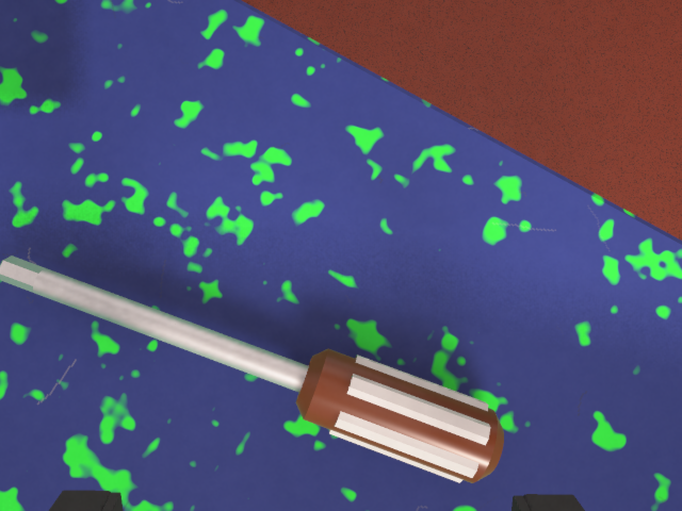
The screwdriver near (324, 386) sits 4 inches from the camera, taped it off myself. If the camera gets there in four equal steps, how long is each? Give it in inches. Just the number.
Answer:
1
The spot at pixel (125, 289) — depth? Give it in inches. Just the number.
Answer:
5
